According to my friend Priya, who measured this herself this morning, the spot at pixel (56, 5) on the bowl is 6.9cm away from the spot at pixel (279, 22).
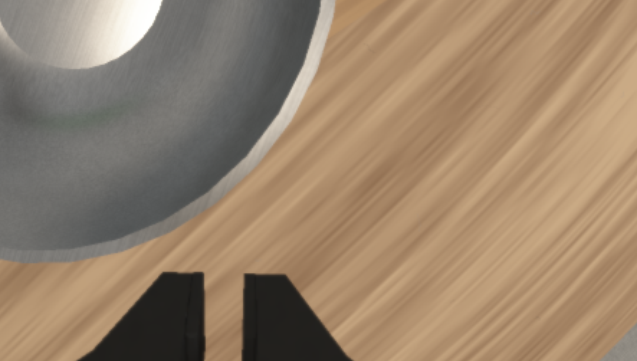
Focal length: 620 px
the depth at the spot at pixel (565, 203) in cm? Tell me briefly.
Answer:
20.5cm.
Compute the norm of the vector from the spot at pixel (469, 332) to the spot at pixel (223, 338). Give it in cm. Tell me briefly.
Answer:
It comes to 8.5cm.
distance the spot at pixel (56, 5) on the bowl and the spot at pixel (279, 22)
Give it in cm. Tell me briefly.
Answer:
6.9cm
